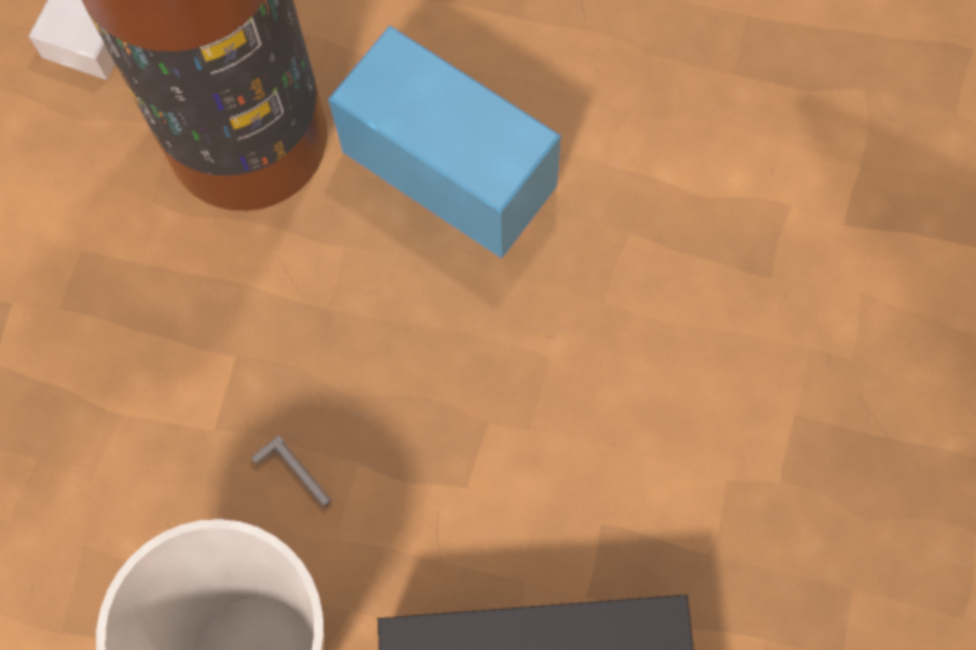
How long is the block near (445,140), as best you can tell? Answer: 10.3 centimeters
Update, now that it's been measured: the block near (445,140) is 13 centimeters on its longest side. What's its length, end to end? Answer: 13 centimeters
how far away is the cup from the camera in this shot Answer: 77.6 centimeters
